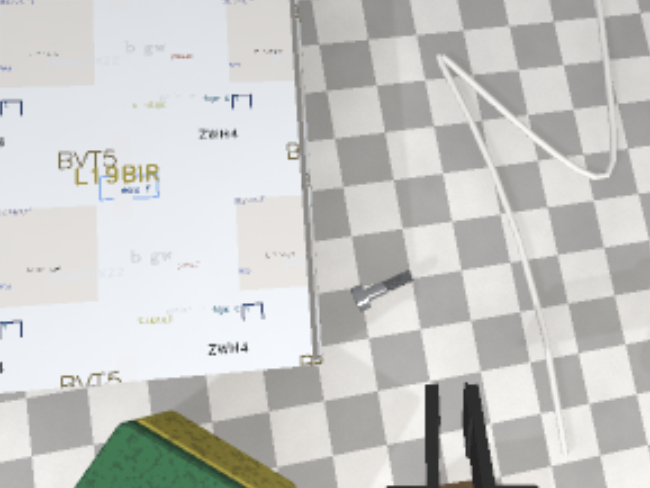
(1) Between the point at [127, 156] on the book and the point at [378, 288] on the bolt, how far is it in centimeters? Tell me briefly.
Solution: Roughly 10.9 centimetres.
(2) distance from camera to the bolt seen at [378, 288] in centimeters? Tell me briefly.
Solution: 18.5 centimetres from the camera.
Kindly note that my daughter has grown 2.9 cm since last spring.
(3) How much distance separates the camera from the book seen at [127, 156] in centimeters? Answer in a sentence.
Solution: That's 19.2 centimetres.
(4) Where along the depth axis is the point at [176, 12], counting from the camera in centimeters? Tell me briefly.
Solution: Depth: 20.7 centimetres.
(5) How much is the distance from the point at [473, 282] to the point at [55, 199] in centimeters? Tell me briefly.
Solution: Straight line: 16.9 centimetres.
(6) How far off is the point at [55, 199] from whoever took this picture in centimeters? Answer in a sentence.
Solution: That's 19.1 centimetres.
